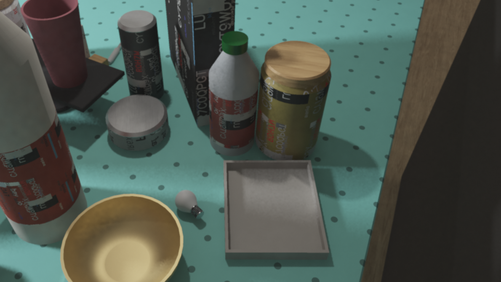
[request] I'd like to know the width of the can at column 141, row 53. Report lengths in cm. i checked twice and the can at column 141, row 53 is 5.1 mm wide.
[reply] It looks closer to 5.1 centimeters, so I'd double-check that 5.1 mm.
